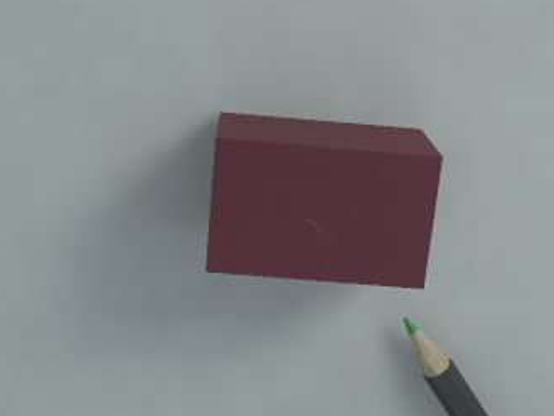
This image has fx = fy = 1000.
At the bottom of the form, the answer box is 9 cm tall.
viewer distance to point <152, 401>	29 cm.
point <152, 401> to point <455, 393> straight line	9 cm.
